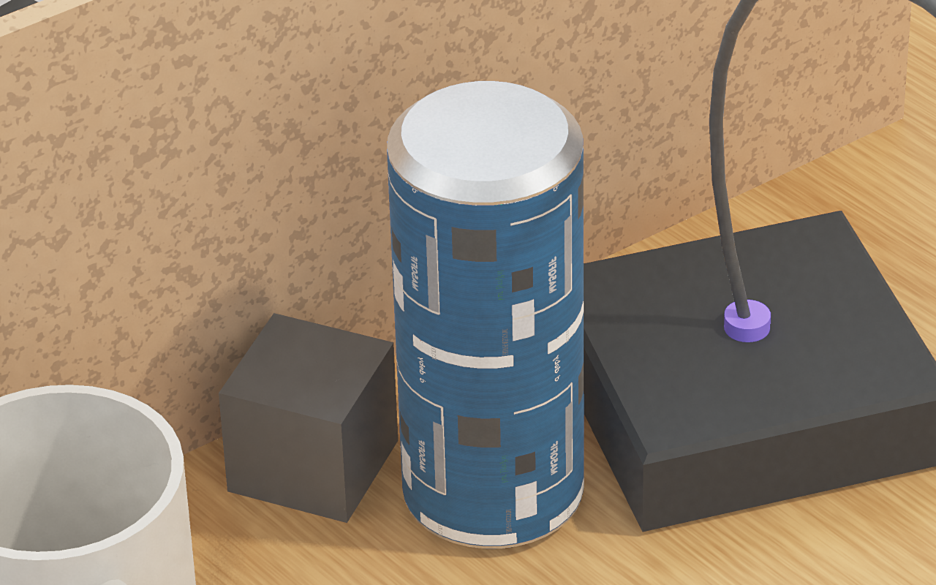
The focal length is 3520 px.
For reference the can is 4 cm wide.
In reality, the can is 4 cm wide.
